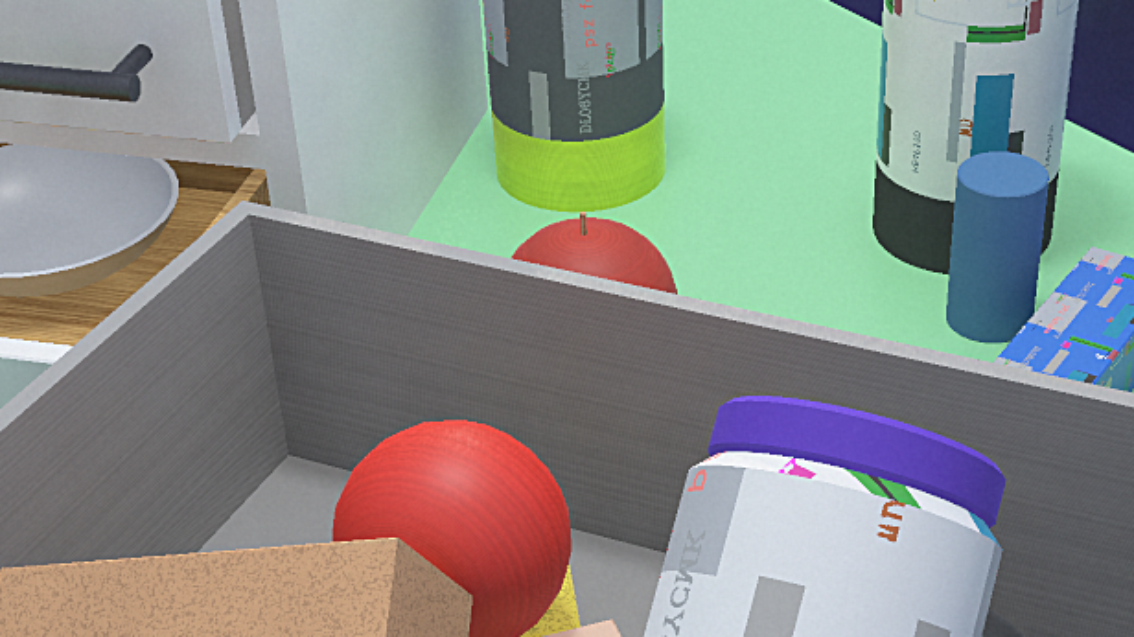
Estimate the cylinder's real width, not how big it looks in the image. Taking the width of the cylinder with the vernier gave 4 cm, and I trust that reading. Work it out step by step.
Real size ≈ 4.0 cm, as given
No estimate is needed, so the answer is 4.0 cm.
